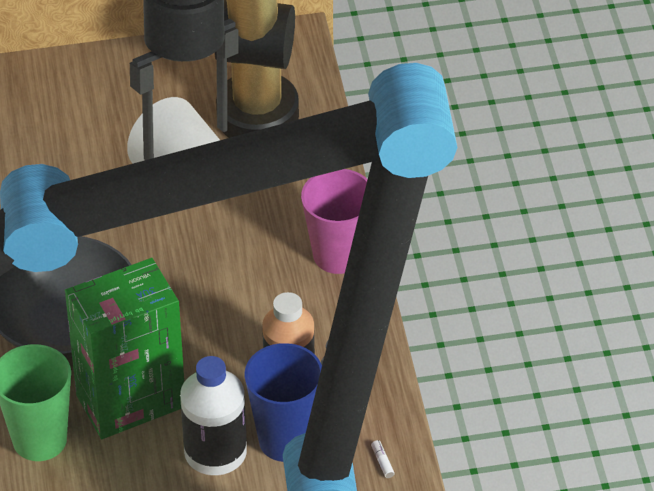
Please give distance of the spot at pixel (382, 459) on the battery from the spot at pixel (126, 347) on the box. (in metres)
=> 0.29 m
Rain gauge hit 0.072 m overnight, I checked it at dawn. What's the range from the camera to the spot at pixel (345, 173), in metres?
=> 3.32 m
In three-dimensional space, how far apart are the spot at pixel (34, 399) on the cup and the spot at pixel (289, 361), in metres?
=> 0.27 m
